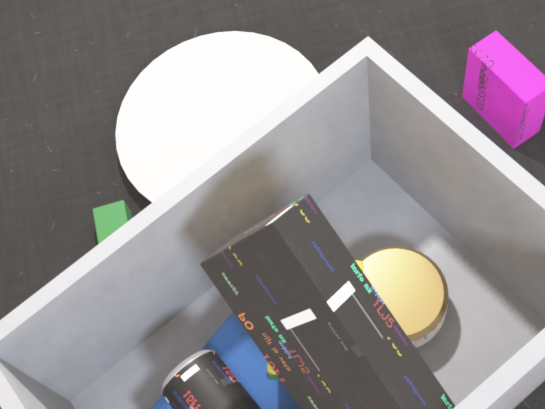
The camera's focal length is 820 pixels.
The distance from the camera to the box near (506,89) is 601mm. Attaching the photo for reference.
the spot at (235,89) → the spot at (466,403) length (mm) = 364
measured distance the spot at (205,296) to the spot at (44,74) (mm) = 272
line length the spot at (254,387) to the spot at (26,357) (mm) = 151
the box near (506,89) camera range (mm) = 601
